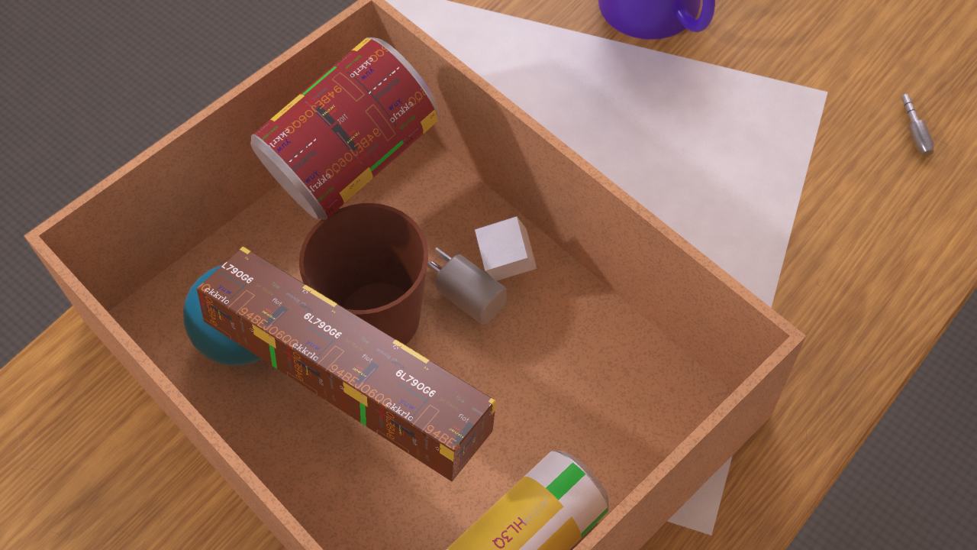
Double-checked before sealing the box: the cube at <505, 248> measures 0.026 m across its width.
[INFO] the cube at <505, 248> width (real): 0.026 m
